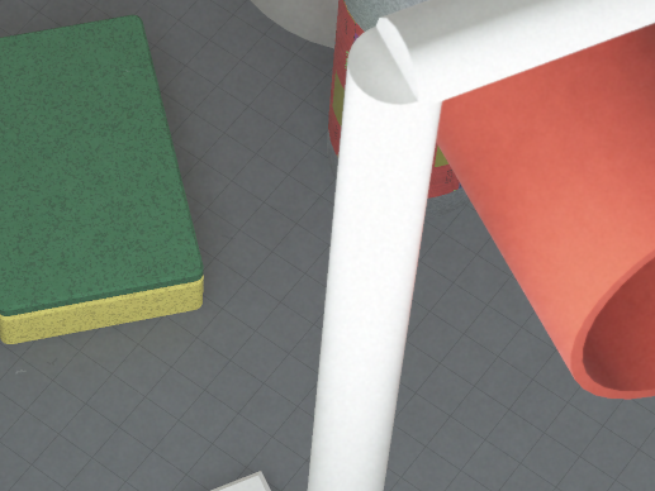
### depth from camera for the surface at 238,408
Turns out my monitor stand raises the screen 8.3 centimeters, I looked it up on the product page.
Approximately 94.4 centimeters.

